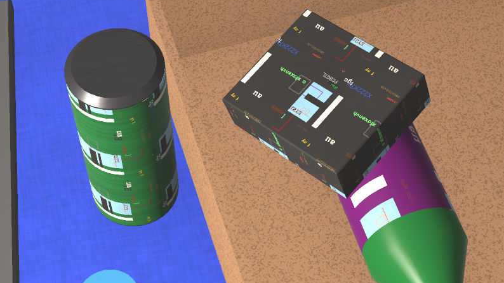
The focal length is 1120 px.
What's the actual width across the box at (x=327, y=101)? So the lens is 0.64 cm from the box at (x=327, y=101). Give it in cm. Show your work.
0.64 cm can't be right, so I'll go by the picture.
Depth ≈ 64.3 cm
Edge pixels: (263, 55), (394, 142)
Size in the image = √((394 − 263)² + (142 − 55)²) = 157 px
Real size = depth × size in the image ÷ focal length = 64.3 × 157 ÷ 1120 = 9.0 cm
